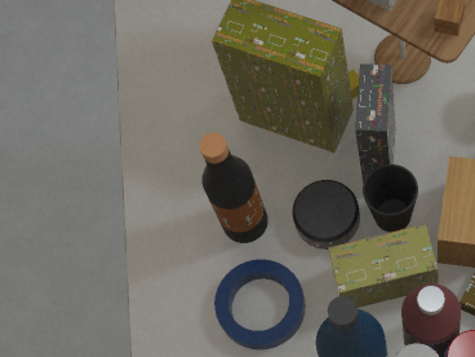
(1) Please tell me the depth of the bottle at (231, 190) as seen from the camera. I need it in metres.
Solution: 1.36 m
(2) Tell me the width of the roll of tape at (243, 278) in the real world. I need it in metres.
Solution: 0.11 m
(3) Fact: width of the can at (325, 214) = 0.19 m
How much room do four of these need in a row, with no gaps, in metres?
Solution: 0.76 m
